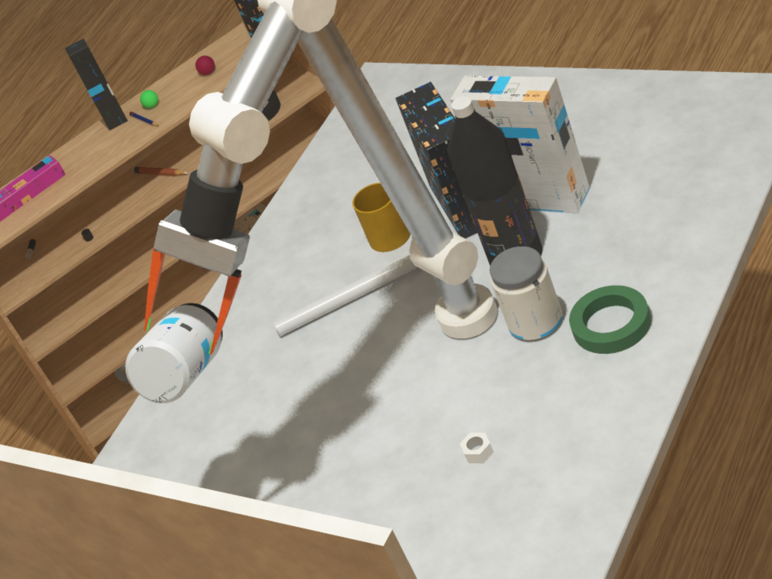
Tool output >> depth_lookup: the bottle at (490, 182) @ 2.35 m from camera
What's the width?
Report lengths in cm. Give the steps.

Depth = 235.0 cm (given)
Endpoints: (462, 190), (516, 171)
Span in pixels = sqrt((516 - 462)^2 + (190 - 171)^2) = 57 px
Focal length ≈ 1570 px
Actual span = depth * span in pixels / focal length = 235.0 * 57 / 1570 = 8.5 cm
